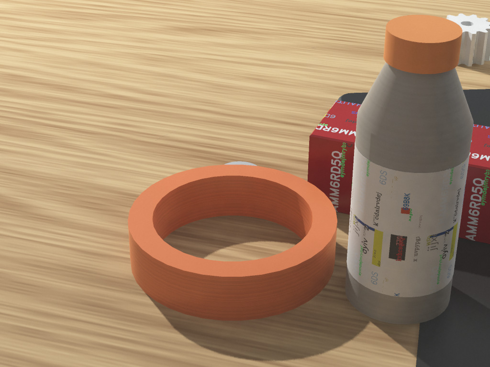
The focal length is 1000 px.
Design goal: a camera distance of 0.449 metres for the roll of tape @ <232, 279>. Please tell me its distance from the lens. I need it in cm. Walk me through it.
Physical size ≈ 9.5 cm
Edge pixels: (129, 242), (335, 242)
Apparent size = 335 - 129 = 206 px
Depth = focal length · physical size / apparent size = 1000 · 9.5 / 206 = 46.1 cm
